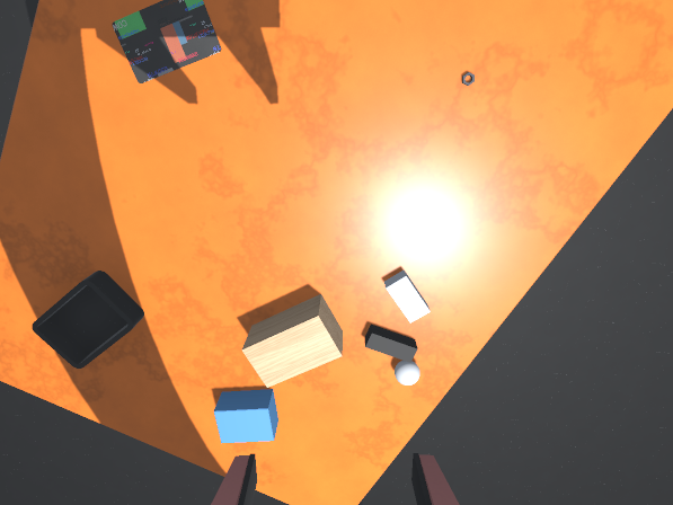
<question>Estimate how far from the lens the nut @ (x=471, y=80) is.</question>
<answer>About 386 millimetres.</answer>
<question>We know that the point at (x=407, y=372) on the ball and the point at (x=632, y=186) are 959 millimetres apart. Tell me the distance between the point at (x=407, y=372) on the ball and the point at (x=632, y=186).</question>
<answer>959 millimetres.</answer>
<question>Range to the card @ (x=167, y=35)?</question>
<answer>About 381 millimetres.</answer>
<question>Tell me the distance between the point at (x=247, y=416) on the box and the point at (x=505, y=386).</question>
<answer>About 1048 millimetres.</answer>
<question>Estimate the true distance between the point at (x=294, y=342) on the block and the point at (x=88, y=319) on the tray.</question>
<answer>About 248 millimetres.</answer>
